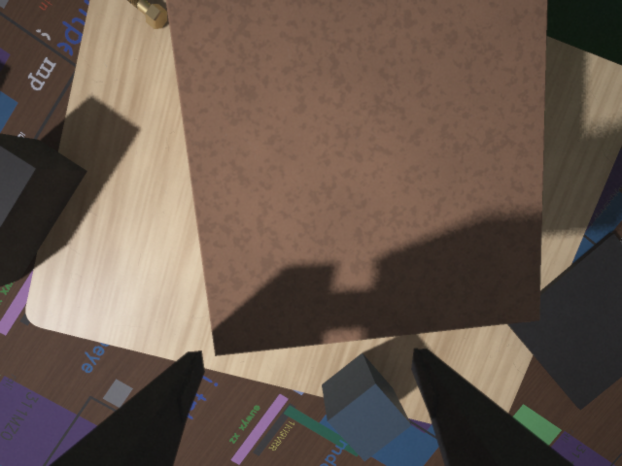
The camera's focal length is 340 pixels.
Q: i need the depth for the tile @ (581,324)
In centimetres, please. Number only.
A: 27.8
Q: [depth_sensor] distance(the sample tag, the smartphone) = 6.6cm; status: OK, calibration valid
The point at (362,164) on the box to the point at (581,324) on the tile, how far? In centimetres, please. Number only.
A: 25.5
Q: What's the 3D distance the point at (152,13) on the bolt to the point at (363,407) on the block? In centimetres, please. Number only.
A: 29.5
